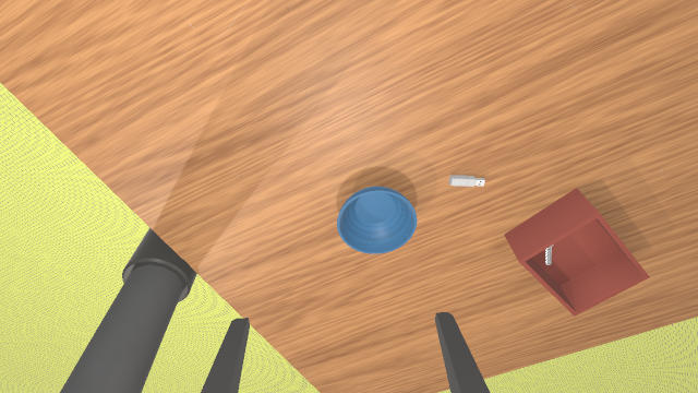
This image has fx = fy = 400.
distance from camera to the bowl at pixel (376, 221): 20.2 inches
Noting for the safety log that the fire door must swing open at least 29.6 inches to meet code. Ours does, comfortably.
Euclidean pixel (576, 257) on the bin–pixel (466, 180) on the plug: 8.7 inches
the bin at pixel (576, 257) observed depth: 21.9 inches
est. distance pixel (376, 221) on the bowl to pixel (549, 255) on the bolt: 9.5 inches
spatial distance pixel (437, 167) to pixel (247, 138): 8.8 inches
